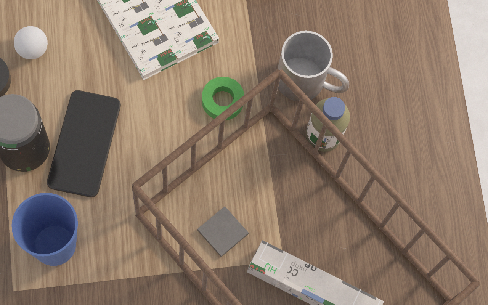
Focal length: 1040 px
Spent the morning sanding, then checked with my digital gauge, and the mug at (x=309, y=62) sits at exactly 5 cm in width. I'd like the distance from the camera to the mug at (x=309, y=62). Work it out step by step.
Real size ≈ 5.0 cm, as given
Opposite edges: (290, 77), (332, 55)
Size in the image = √((332 − 290)² + (77 − 55)²) = 47 px
Depth = focal length × real size / size in the image = 1040 × 5.0 / 47 = 110.6 cm
